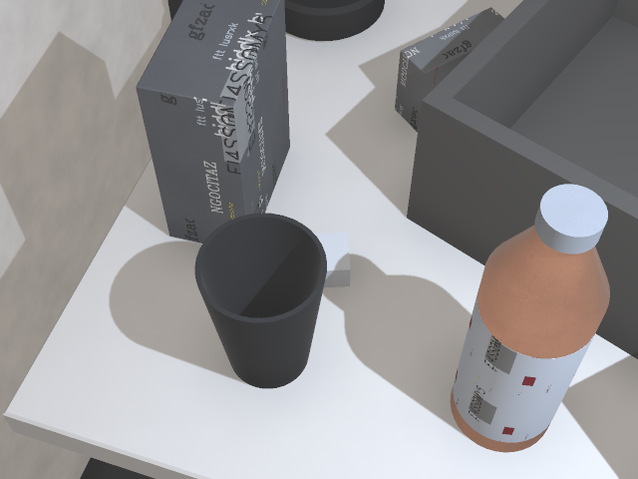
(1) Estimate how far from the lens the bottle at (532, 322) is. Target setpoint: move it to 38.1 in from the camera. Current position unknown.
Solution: 17 in
